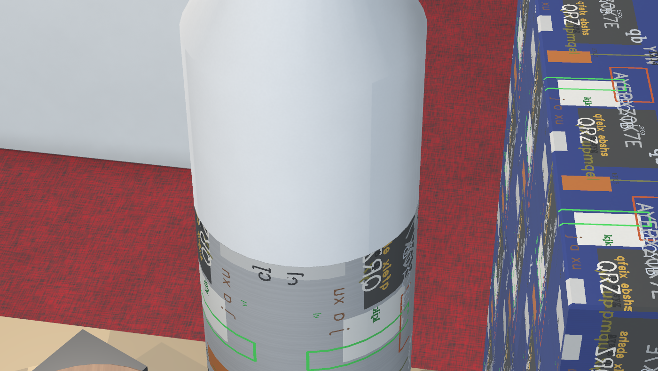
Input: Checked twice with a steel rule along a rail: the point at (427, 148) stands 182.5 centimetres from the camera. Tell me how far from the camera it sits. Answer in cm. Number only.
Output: 182.5
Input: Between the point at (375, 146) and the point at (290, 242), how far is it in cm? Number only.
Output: 4.9
